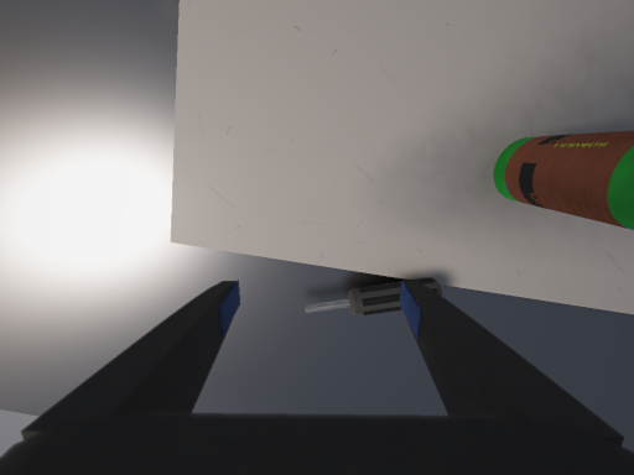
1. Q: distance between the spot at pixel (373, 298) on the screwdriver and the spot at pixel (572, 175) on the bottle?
Approximately 156 mm.
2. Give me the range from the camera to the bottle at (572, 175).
It's 172 mm away.
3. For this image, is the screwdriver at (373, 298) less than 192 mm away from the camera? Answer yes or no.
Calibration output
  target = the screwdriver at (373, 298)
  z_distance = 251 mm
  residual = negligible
no
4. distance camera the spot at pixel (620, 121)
The camera is 237 mm from the spot at pixel (620, 121).
